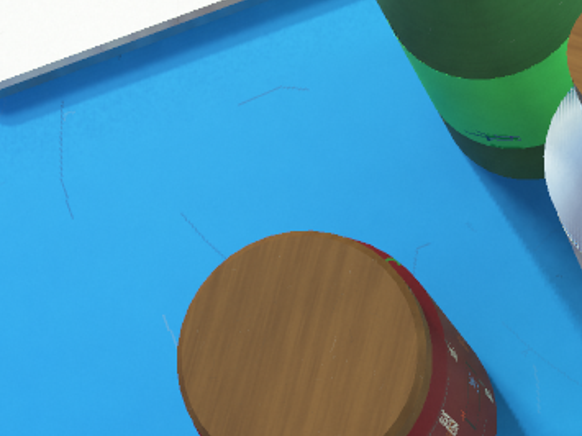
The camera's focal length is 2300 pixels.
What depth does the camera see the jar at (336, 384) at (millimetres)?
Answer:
about 610 millimetres
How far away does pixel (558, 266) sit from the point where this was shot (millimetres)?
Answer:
about 741 millimetres
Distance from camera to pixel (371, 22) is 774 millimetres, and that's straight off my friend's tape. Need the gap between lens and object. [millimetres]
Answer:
774 millimetres
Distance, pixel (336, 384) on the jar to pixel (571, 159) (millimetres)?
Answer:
about 88 millimetres
